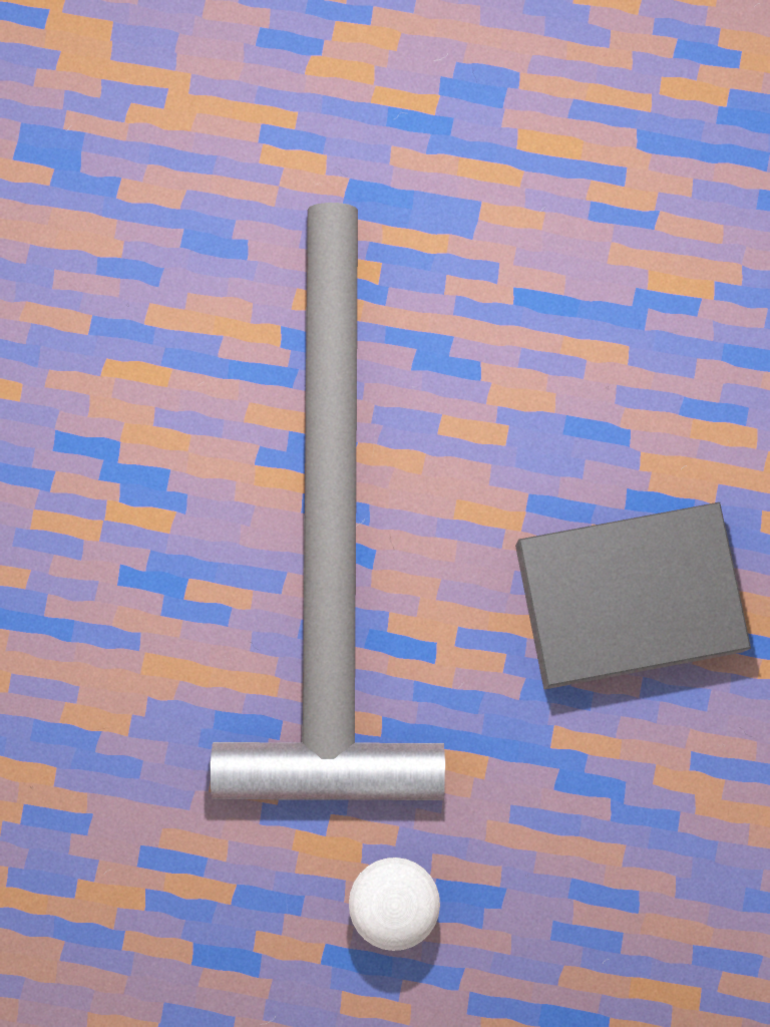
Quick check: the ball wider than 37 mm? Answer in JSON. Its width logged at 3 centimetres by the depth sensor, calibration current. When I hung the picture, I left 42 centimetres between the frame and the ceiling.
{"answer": false}
